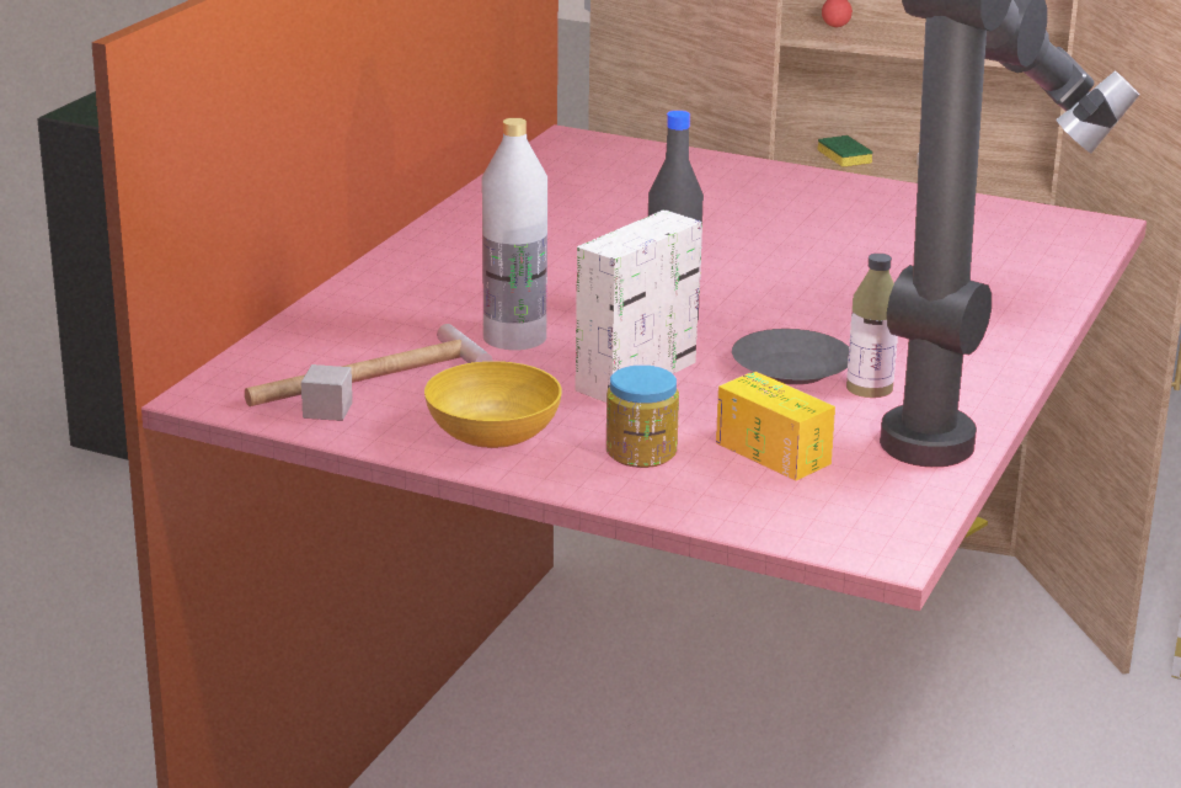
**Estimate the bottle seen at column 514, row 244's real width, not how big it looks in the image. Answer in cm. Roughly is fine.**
9

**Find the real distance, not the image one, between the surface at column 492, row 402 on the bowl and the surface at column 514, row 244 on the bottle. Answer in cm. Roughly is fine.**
24

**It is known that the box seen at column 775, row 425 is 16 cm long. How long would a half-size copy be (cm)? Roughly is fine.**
8

